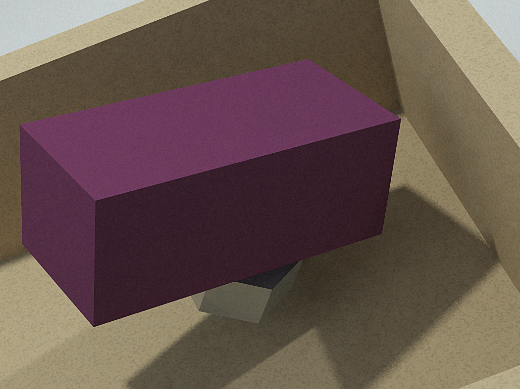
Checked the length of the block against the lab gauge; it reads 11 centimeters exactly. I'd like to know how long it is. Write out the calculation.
True size ≈ 11.0 cm (your figure)
Answer: 11.0 cm
